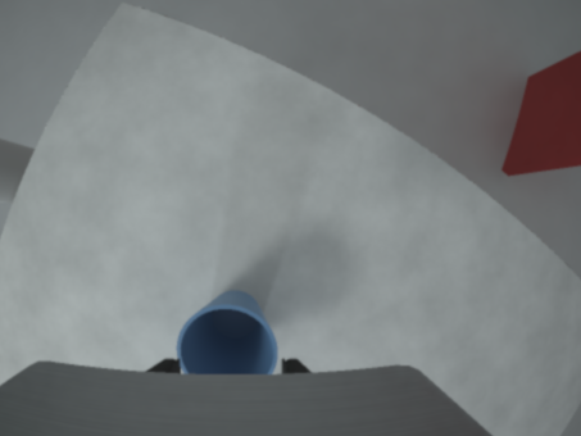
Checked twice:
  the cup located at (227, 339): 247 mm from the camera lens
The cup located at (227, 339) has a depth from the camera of 247 mm.
